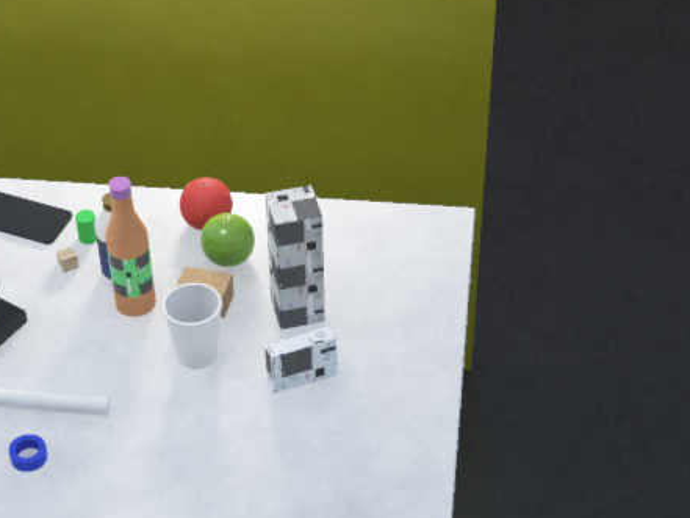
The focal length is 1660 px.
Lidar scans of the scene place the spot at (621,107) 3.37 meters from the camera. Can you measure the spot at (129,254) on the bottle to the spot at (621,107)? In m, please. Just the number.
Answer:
1.61
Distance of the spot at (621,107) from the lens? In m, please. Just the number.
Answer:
3.37
